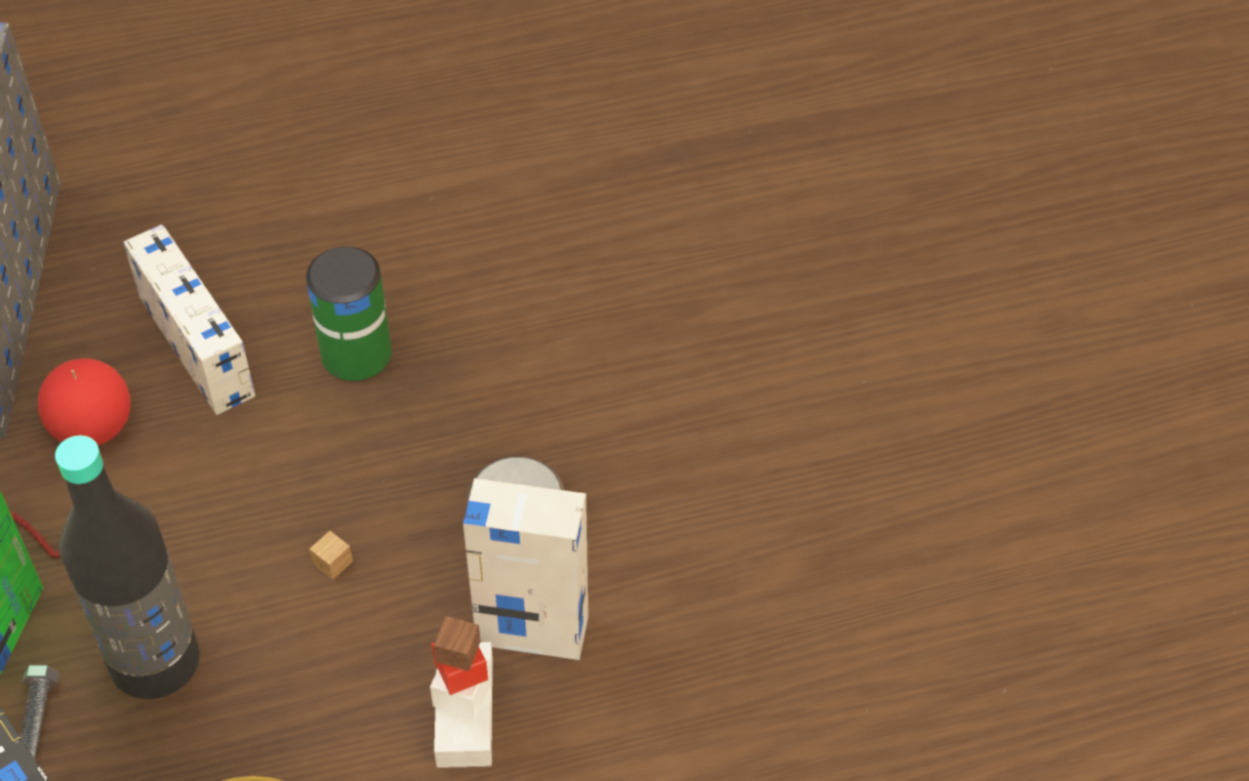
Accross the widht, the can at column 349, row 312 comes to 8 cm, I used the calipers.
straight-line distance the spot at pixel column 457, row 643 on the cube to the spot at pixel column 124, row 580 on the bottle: 32 cm
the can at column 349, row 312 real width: 8 cm
